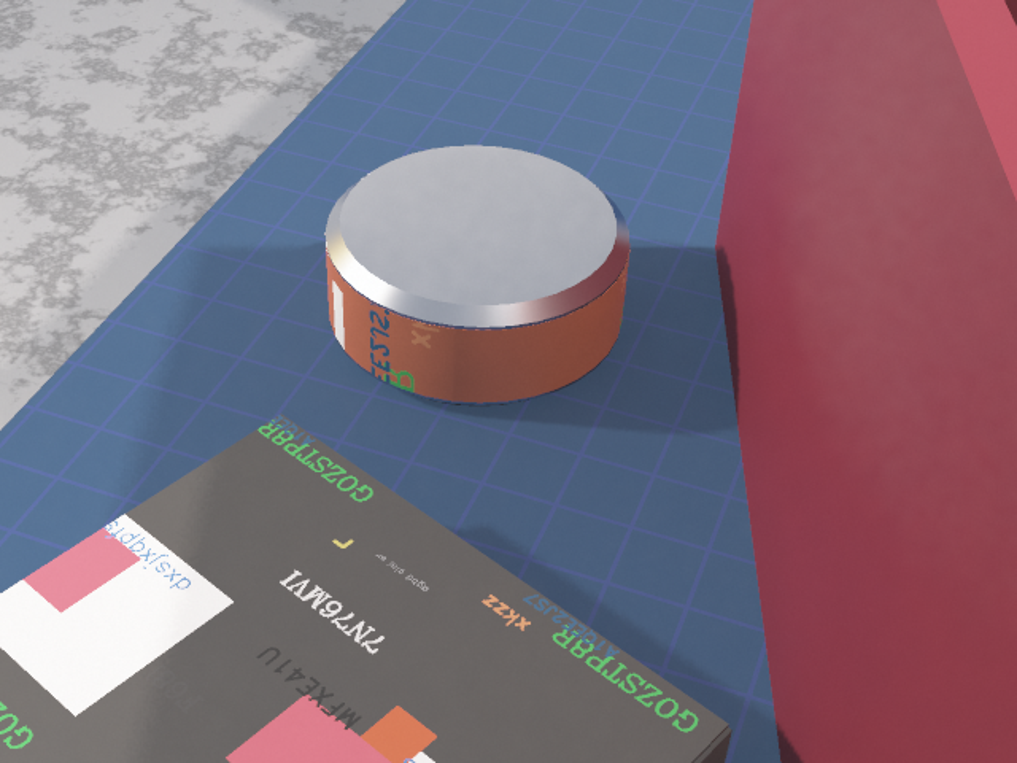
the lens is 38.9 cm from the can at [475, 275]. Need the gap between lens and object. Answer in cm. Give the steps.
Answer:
Distance from the camera ≈ 38.9 cm (given)
There's nothing to calculate: the depth is 38.9 cm.
